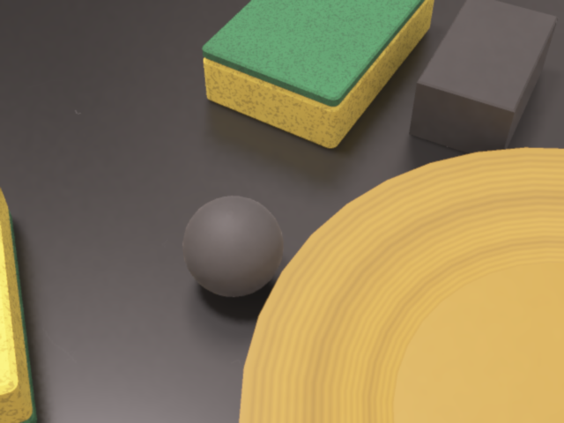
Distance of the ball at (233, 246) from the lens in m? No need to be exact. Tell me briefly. In camera coordinates, the ball at (233, 246) has a depth of 0.3m.
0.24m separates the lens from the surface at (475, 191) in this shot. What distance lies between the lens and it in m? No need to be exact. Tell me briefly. Relative to the camera, the surface at (475, 191) sits at a depth of 0.24m.
